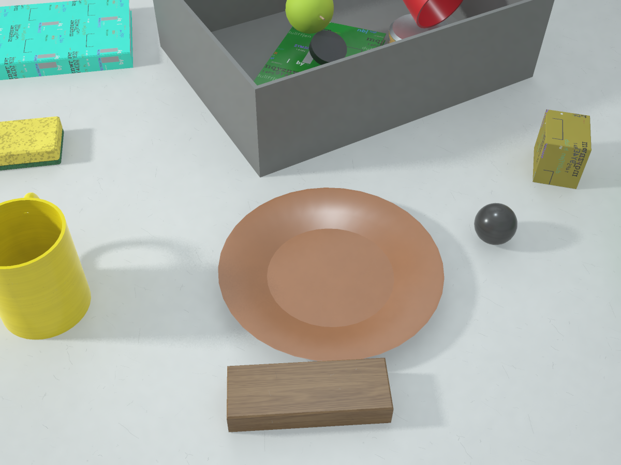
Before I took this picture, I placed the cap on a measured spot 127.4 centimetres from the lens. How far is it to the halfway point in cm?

63.7 centimetres.

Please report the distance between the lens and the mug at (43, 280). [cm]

83.7 centimetres.

